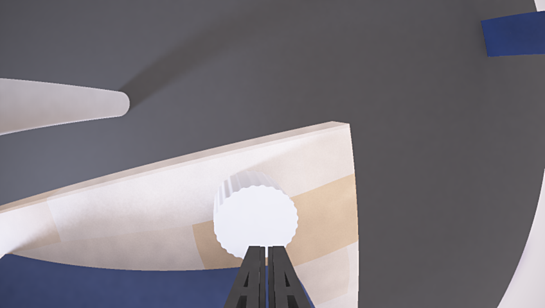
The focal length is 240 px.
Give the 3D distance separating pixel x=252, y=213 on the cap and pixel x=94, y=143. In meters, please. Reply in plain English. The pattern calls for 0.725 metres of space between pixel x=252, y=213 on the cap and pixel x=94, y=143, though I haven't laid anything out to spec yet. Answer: Straight line: 0.908 metres.
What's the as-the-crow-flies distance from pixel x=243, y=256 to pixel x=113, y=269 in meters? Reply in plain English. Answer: I get 0.105 metres.
